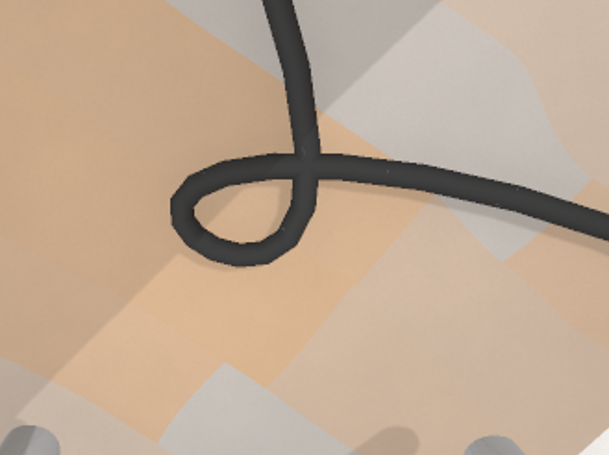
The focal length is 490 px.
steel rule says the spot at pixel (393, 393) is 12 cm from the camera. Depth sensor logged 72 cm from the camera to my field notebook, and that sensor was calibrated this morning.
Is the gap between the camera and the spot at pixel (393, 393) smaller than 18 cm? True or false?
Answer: True
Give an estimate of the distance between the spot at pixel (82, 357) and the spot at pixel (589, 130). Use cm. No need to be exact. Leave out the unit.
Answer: 12
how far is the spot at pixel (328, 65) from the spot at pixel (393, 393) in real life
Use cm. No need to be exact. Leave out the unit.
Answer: 8
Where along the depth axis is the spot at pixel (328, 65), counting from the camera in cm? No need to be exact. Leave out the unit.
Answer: 10
